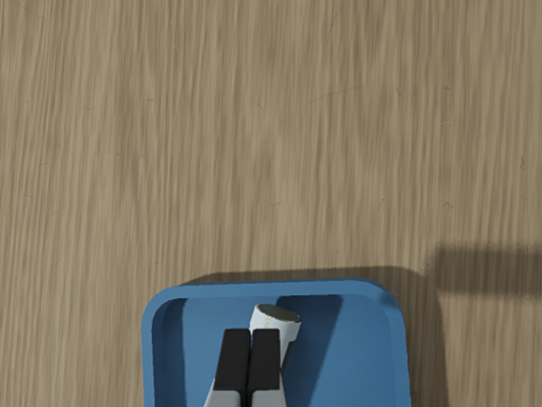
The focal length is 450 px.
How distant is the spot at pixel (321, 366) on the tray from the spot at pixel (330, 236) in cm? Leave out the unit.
5.8
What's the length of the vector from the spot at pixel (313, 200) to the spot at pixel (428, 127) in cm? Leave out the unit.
6
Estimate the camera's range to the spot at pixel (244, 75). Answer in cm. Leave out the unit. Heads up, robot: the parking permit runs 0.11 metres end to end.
21.9
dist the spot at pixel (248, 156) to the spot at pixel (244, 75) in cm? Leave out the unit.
3.9
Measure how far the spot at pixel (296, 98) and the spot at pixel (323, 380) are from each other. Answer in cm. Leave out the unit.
12.9
